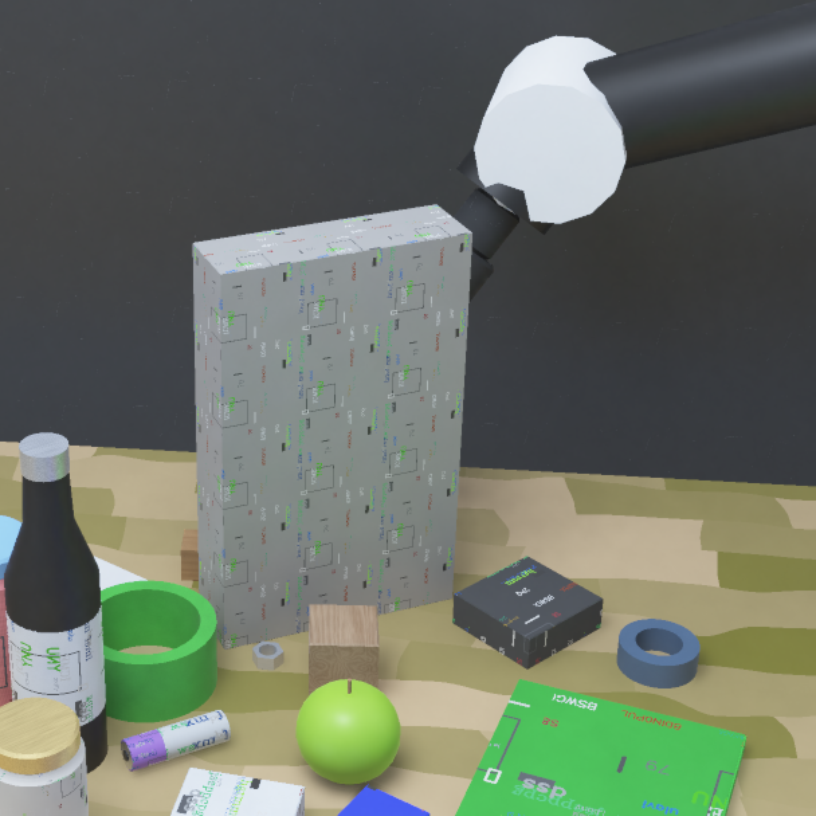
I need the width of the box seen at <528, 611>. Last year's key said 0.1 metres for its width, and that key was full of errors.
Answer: 0.08 metres
